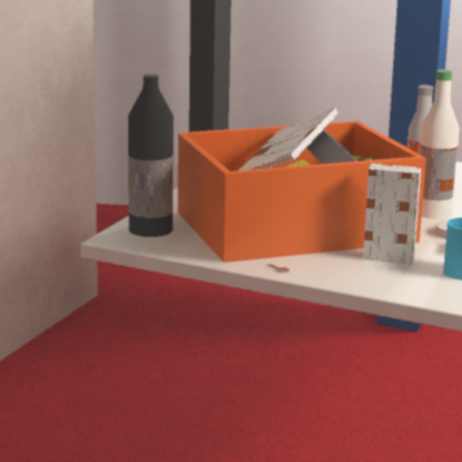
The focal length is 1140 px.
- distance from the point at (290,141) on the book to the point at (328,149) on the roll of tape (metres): 0.08
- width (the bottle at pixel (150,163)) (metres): 0.09
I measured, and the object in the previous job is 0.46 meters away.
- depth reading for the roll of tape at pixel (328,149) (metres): 2.19
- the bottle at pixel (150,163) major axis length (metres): 0.32
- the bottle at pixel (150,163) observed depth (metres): 2.18
